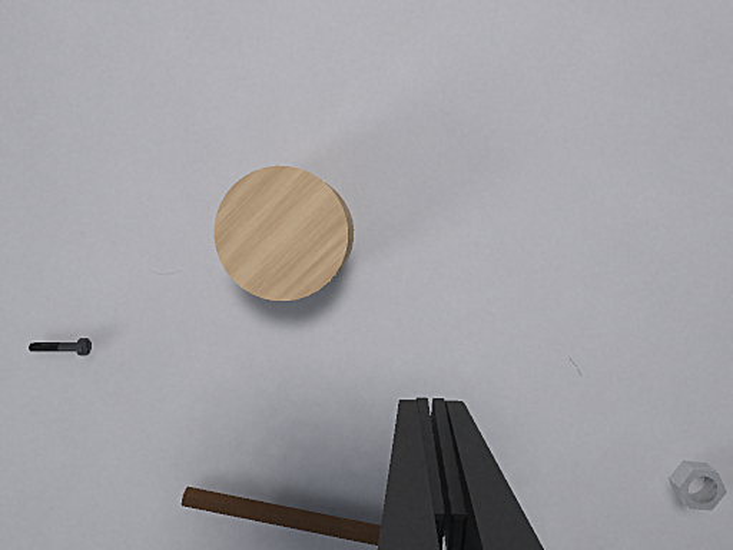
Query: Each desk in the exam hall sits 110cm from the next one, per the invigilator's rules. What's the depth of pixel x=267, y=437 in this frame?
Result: 18.3cm
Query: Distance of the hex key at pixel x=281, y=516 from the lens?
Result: 17.8cm
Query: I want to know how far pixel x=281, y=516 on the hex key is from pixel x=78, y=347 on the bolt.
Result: 8.6cm
